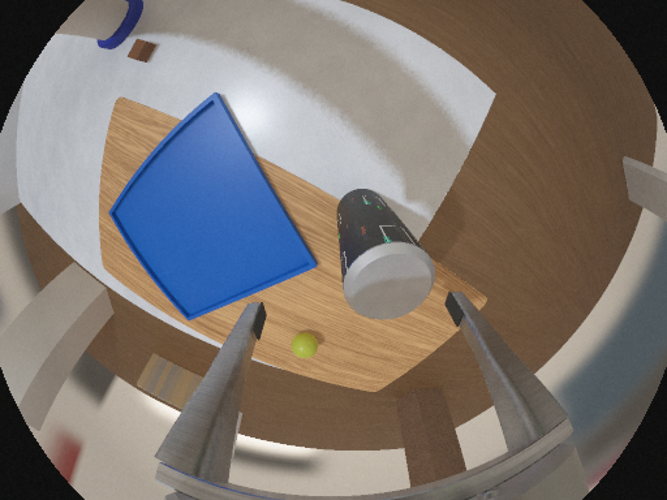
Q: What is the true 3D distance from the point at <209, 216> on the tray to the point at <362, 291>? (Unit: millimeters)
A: 206
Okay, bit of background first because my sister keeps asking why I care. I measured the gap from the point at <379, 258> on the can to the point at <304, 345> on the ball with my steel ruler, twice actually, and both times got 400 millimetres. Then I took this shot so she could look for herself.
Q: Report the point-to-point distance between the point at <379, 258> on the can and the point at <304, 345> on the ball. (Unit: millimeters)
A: 400
